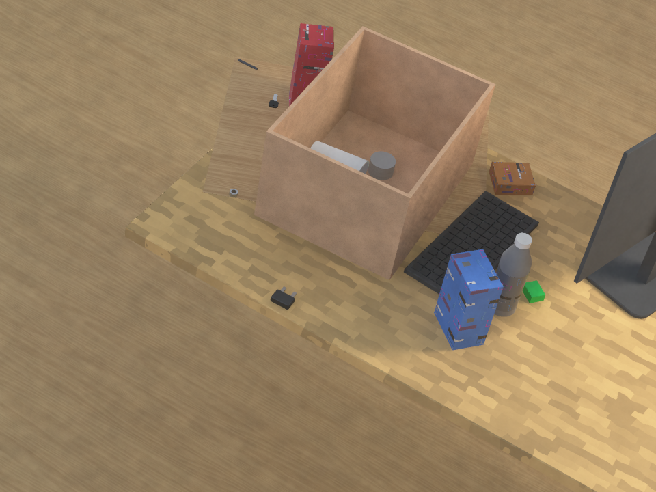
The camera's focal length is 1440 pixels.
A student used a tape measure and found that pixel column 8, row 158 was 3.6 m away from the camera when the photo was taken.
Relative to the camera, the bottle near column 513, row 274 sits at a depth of 2.51 m.
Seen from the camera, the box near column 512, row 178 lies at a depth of 2.81 m.
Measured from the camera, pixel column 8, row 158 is 3.6 m away.
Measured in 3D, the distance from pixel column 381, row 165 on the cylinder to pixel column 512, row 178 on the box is 0.26 m.
